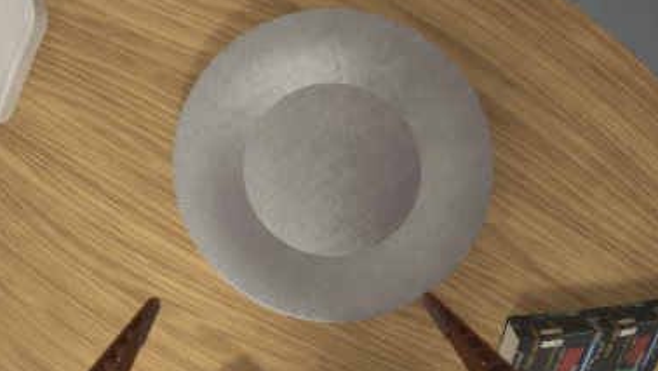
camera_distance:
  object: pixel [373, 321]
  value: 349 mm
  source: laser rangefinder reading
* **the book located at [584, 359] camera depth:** 311 mm
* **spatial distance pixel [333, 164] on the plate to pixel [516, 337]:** 228 mm
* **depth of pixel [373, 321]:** 349 mm
